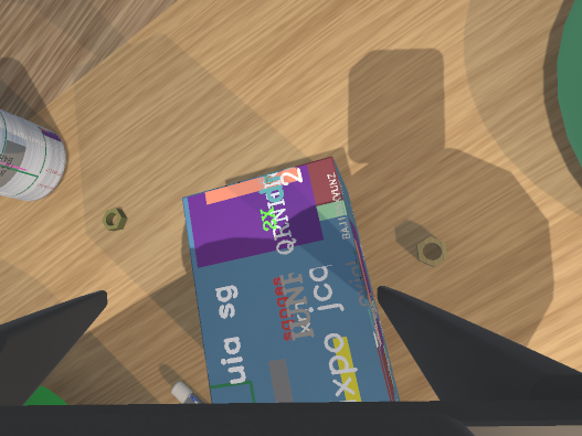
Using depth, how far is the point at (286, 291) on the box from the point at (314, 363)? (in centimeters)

2.7

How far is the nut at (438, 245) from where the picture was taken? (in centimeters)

20.2

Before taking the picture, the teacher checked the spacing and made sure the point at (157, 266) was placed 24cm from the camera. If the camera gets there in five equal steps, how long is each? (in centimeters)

4.8

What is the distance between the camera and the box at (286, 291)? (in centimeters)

15.1

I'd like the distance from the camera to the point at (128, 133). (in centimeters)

25.9

